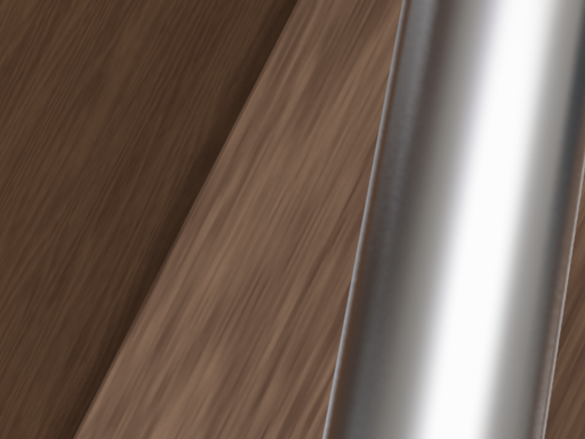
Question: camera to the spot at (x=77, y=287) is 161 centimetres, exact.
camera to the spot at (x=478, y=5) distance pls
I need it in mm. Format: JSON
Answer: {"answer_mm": 542}

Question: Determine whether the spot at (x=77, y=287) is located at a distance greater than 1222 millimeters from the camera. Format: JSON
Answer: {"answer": true}

